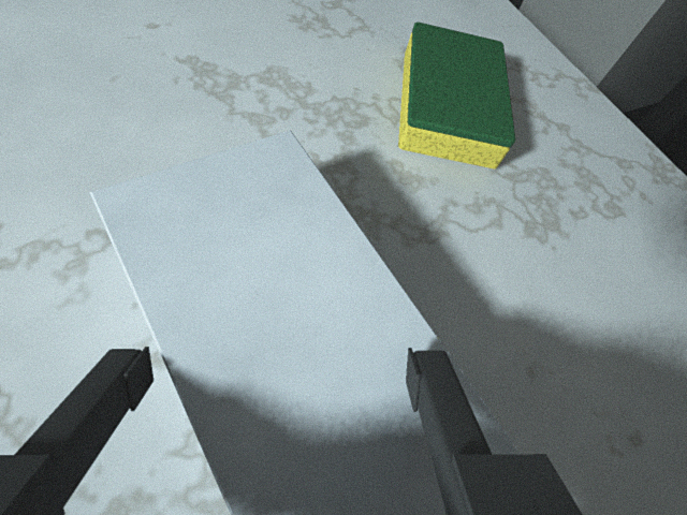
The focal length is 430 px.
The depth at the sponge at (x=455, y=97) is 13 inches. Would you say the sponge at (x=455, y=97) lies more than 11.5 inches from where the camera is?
yes
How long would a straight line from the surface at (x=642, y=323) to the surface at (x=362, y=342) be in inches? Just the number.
8.5
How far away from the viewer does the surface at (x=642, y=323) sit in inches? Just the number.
11.6
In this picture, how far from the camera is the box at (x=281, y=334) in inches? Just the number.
7.6
